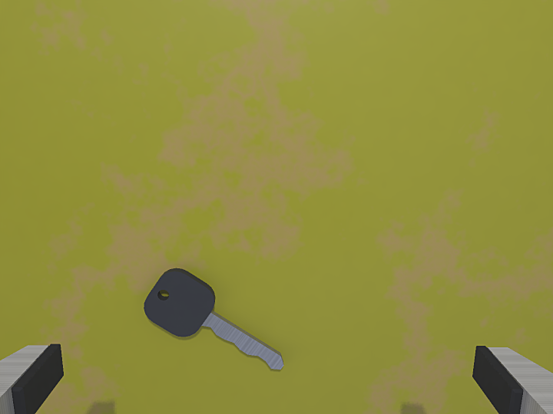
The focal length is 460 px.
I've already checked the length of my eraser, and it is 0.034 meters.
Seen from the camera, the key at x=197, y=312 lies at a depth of 0.16 meters.
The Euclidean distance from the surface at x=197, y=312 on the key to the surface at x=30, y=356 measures 0.07 meters.
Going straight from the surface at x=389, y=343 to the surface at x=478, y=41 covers 0.11 meters.
